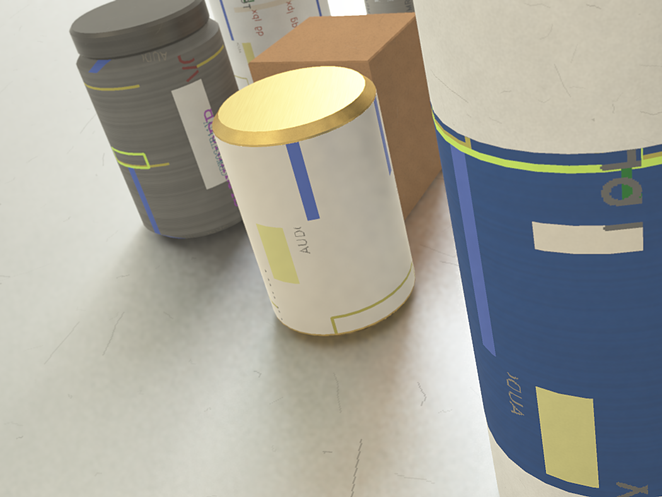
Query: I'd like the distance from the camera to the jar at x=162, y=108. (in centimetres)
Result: 44.1
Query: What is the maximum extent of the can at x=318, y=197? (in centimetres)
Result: 12.5
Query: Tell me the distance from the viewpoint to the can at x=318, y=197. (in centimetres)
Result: 34.3
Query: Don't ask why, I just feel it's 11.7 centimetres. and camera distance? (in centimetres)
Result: 34.3
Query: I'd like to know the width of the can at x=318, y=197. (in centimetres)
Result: 7.1
